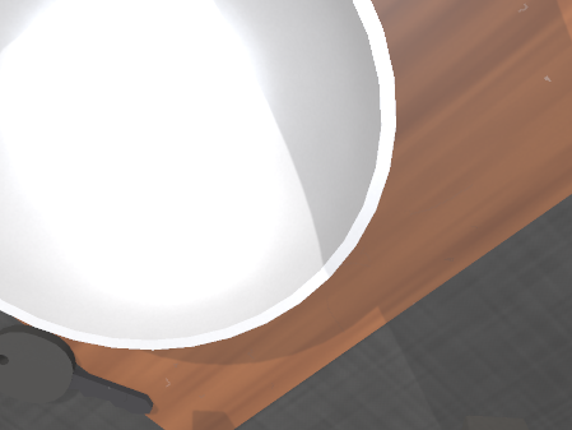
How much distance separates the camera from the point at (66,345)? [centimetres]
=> 20.2
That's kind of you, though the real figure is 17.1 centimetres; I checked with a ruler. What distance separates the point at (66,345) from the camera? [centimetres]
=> 17.1
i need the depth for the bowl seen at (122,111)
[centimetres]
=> 13.9
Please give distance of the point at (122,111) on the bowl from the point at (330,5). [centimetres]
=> 4.9
